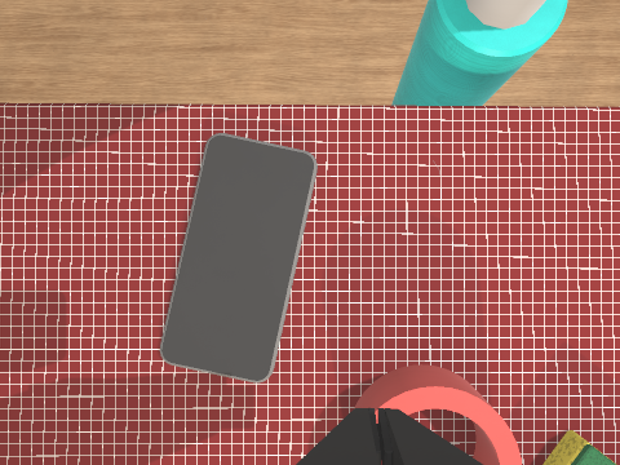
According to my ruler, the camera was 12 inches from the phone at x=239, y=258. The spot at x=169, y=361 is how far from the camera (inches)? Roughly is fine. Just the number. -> 12
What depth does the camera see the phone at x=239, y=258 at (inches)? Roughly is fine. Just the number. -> 12
